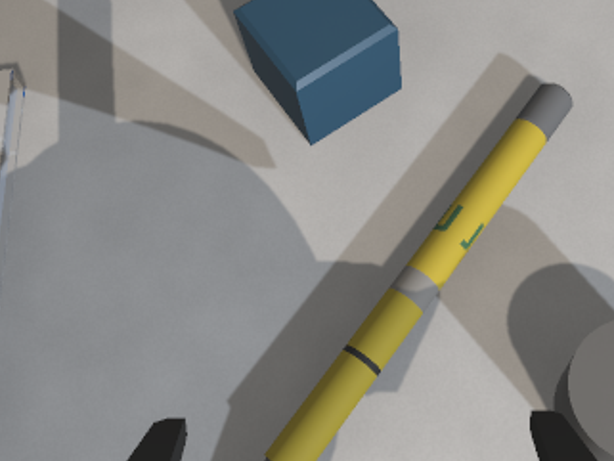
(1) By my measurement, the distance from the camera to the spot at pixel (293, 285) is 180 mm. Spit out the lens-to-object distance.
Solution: 180 mm.
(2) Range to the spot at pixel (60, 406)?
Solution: 177 mm.
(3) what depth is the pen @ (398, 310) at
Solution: 166 mm.
